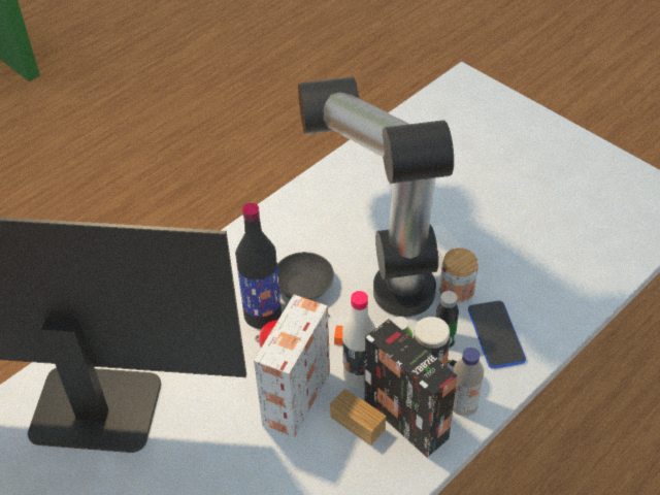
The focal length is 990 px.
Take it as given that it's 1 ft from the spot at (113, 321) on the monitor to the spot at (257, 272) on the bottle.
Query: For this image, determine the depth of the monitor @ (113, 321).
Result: About 5.2 ft
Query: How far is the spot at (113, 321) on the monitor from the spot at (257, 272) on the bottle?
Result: 1 ft
